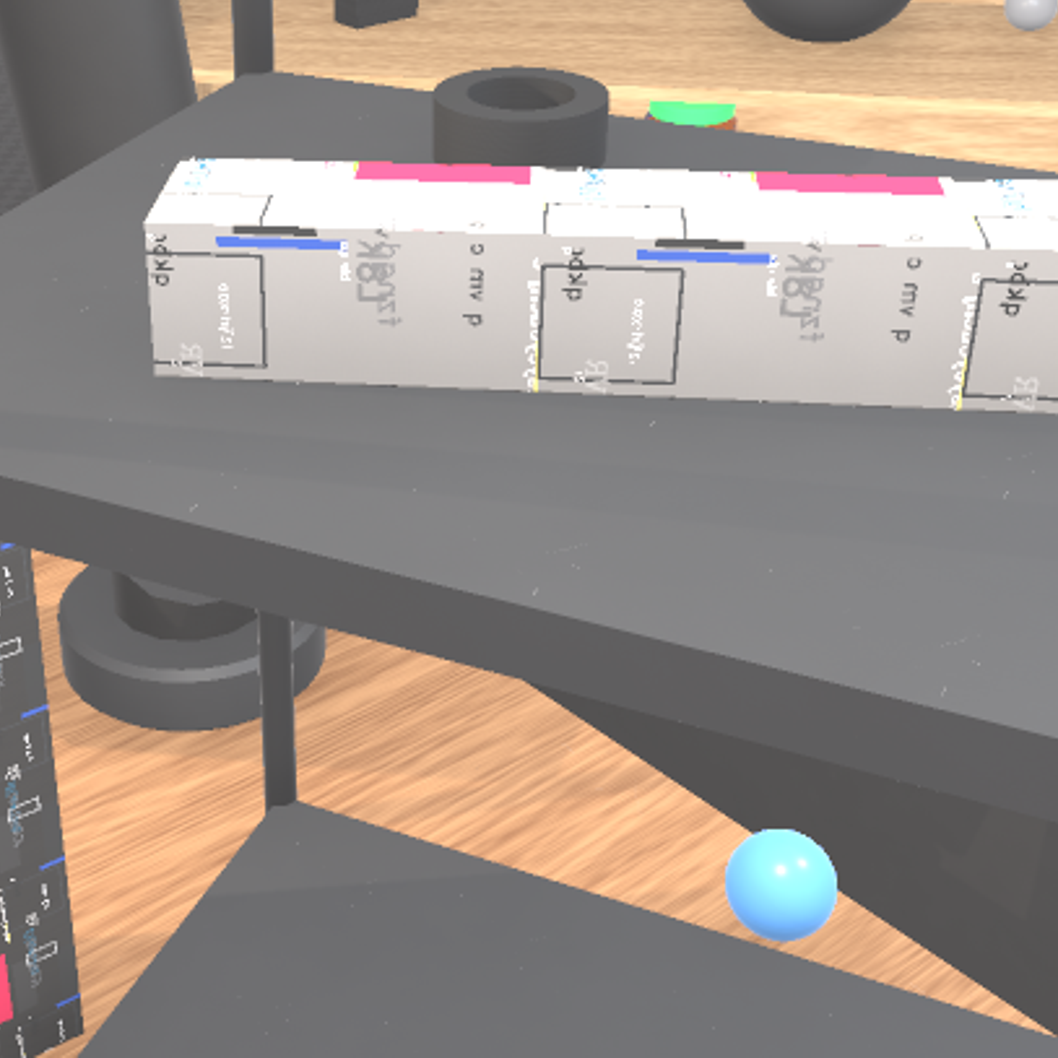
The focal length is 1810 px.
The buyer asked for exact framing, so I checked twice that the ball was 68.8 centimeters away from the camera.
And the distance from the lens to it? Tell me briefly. That's given as 68.8 centimeters.
